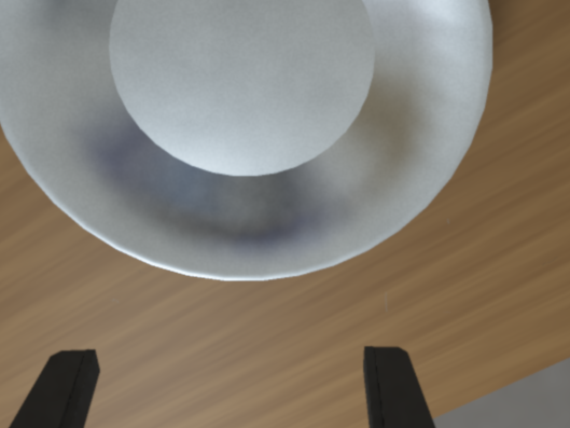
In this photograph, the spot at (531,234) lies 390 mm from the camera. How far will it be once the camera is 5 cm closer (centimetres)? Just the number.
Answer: 34
